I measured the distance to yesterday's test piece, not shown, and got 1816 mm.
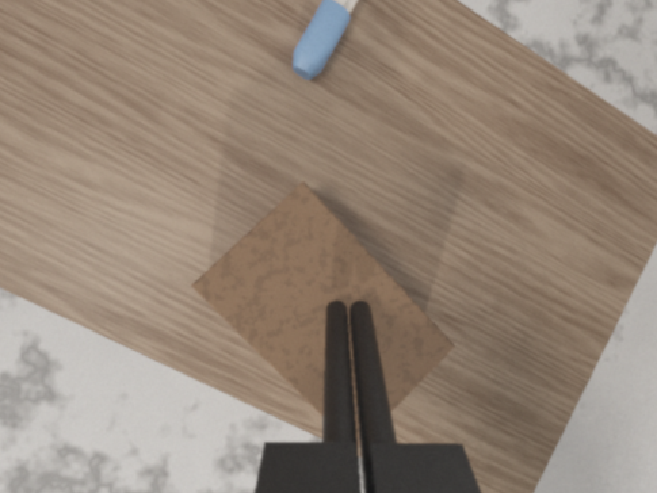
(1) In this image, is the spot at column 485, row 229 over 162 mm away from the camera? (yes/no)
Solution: Yes
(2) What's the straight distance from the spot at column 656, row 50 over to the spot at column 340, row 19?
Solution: Around 176 mm
